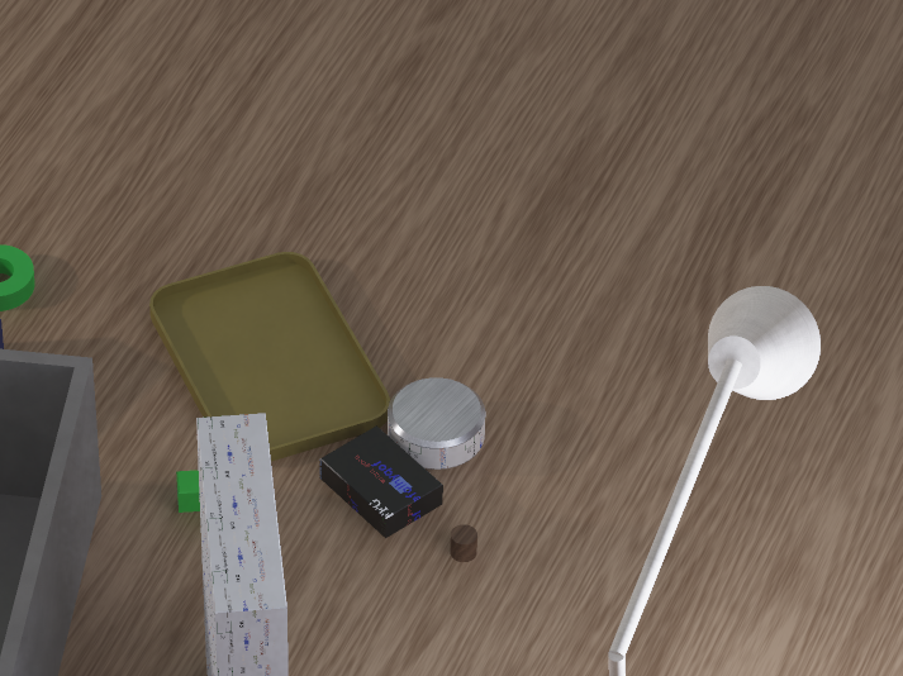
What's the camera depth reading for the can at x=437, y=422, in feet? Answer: 11.4
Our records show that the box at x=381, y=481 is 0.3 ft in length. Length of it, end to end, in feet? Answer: 0.3
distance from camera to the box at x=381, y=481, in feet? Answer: 10.8
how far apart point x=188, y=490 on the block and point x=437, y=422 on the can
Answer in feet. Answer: 0.7
